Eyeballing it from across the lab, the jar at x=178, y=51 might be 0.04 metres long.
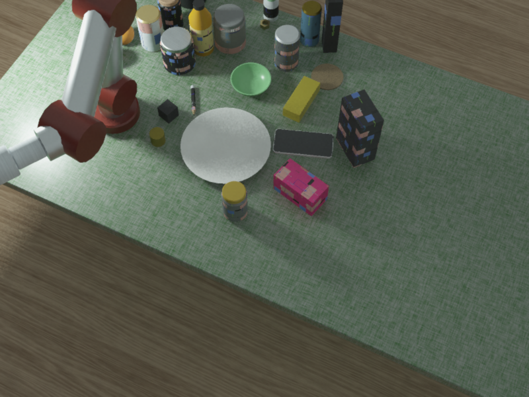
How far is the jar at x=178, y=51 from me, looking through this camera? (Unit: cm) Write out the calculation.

Actual span ≈ 12.5 cm
Edge pixels: (174, 27), (181, 74)
Span in pixels = √((181 − 174)² + (74 − 27)²) = 48 px
Focal length ≈ 770 px
Depth = focal length × actual span / span in pixels = 770 × 12.5 / 48 = 200.5 cm
